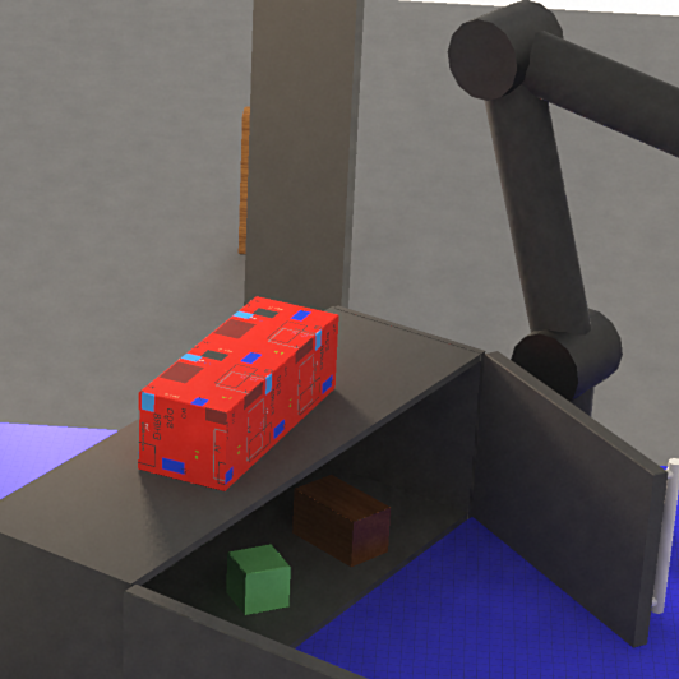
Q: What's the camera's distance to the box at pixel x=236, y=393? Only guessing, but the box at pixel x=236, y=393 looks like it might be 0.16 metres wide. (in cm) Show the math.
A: Real size ≈ 9.8 cm
Endpoints: (195, 347), (280, 437)
Size in the image = sqrt((280 - 195)^2 + (437 - 347)^2) = 124 px
Focal length ≈ 2500 px
Distance from the camera = focal length * real size / size in the image = 2500 * 9.8 / 124 = 197.6 cm
